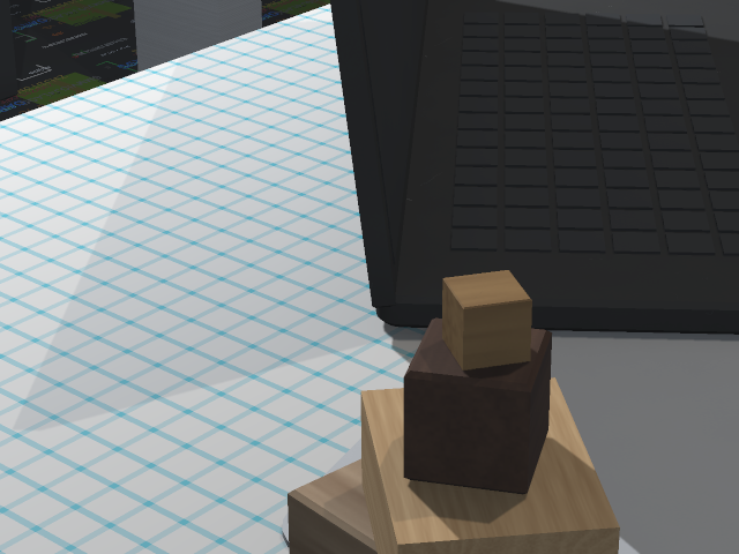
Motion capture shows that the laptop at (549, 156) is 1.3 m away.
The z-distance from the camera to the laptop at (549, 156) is 1.3 m.
